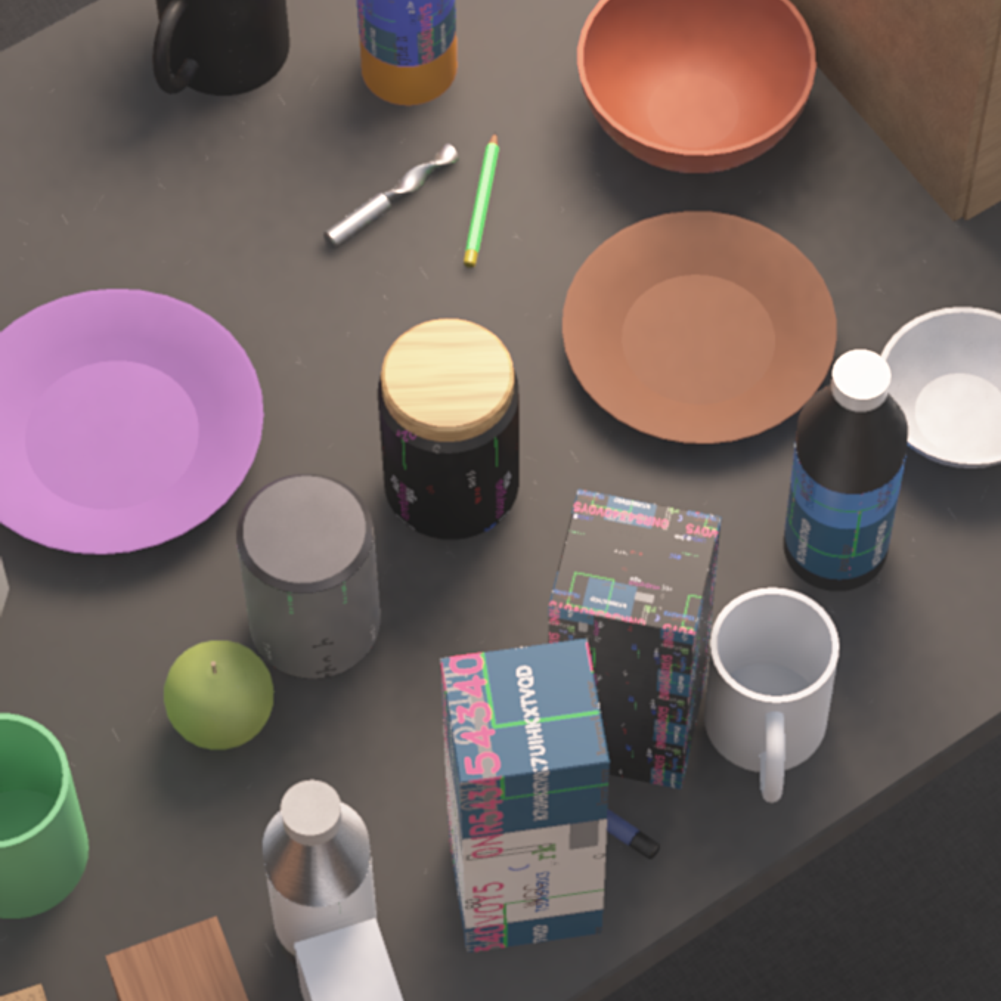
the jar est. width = 0.08 meters
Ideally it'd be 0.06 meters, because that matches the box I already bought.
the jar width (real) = 0.08 meters
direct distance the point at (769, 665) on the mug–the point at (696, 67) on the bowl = 0.42 meters
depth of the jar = 1.91 meters
